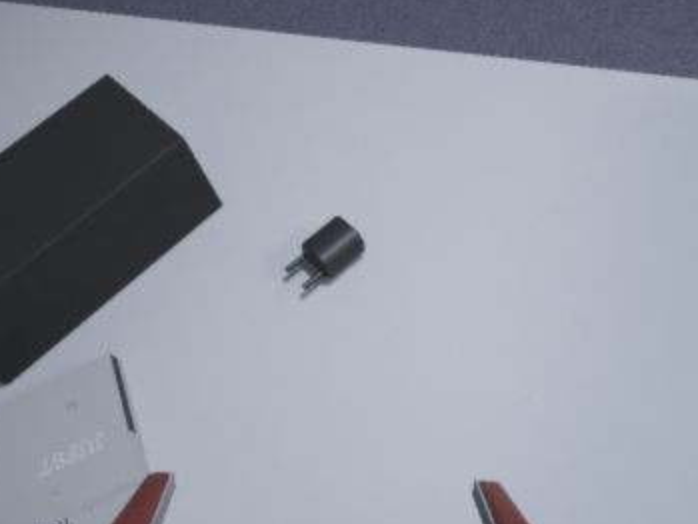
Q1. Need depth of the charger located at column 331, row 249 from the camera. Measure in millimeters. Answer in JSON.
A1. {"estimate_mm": 349}

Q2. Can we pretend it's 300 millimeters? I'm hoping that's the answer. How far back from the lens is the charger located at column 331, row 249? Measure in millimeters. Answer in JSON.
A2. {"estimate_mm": 349}

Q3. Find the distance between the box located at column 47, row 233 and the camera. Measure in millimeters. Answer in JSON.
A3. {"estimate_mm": 328}

